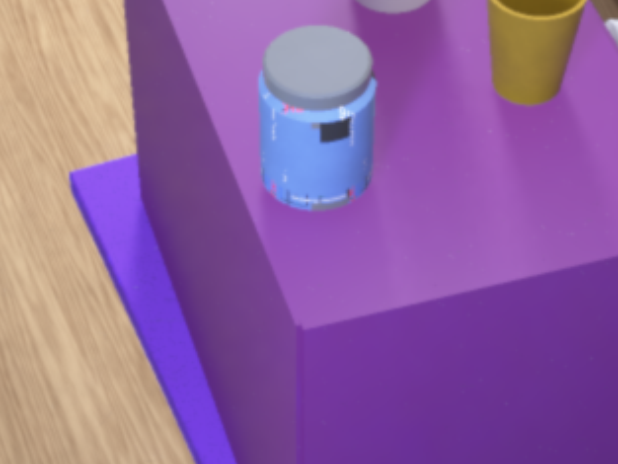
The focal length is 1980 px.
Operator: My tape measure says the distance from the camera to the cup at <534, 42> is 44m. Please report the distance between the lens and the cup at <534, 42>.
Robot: It looks closer to 1.34m, so I'd double-check that 44m.
